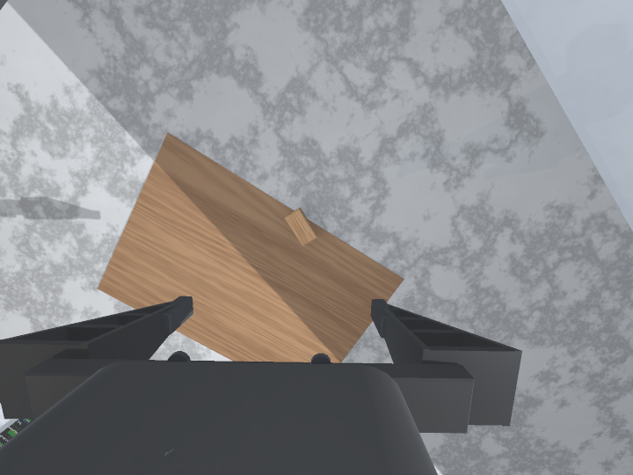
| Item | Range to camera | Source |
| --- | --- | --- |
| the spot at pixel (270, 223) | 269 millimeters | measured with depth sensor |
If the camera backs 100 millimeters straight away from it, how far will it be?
369 millimeters
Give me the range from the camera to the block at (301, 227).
251 millimeters
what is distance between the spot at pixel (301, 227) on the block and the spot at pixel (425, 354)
205 millimeters
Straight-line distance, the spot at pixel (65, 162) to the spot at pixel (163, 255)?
144 millimeters
